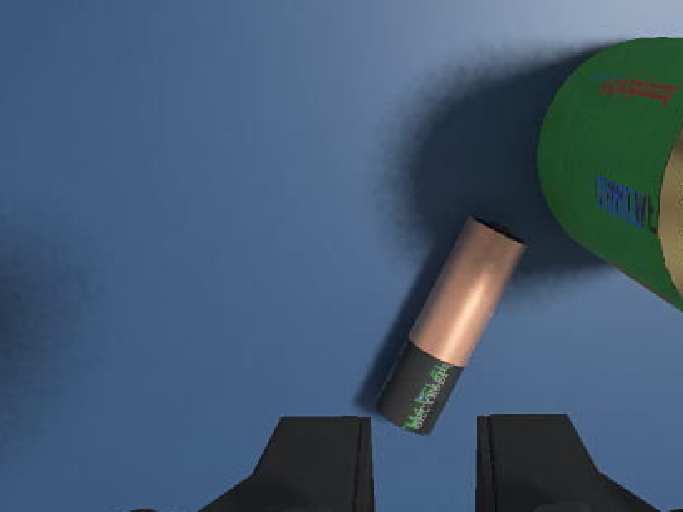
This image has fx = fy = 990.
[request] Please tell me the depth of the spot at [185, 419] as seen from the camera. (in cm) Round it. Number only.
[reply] 33
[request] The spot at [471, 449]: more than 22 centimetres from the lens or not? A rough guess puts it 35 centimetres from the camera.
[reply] Yes.
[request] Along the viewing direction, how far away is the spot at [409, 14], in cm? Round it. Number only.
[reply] 31
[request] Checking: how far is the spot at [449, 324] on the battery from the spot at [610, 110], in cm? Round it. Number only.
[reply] 9
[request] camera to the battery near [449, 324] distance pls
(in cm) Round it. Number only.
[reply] 31
